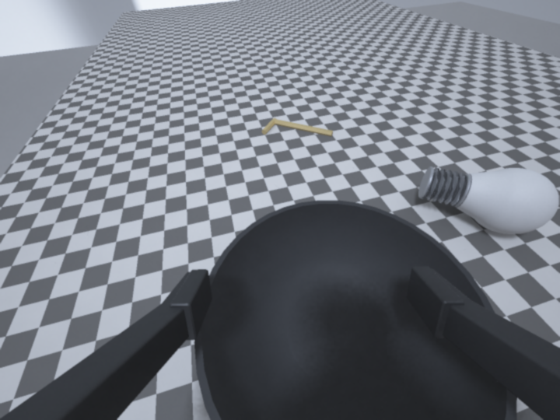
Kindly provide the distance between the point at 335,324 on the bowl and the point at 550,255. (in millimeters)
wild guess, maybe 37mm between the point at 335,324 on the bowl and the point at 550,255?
161mm.
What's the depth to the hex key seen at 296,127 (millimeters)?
284mm.
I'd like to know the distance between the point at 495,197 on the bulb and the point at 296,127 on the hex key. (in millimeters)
196mm.
